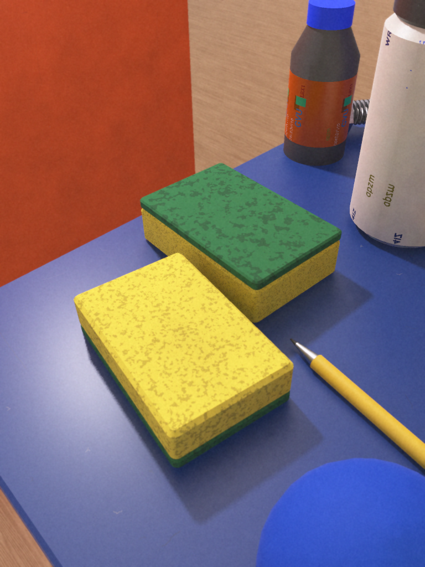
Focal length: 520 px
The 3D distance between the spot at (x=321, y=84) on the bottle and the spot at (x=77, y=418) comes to 27 cm.
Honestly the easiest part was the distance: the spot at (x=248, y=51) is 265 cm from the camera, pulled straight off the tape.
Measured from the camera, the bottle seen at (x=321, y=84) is 35 cm away.
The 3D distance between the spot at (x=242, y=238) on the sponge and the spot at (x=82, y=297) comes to 9 cm.
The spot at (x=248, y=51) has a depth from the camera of 265 cm.
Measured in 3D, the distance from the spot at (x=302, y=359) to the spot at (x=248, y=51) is 269 cm.
